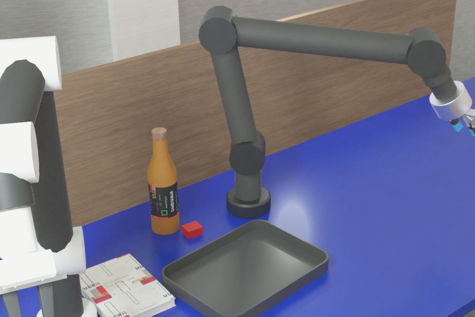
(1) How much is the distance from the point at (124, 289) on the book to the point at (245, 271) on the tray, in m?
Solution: About 0.24 meters apart.
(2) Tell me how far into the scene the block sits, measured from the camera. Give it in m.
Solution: It's roughly 1.66 meters from the lens.
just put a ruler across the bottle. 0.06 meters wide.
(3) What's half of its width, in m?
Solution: That comes to 0.03 meters.
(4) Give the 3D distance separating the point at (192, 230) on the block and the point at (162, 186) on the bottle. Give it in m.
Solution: Straight line: 0.12 meters.
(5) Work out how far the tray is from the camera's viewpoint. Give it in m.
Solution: The depth is 1.57 meters.
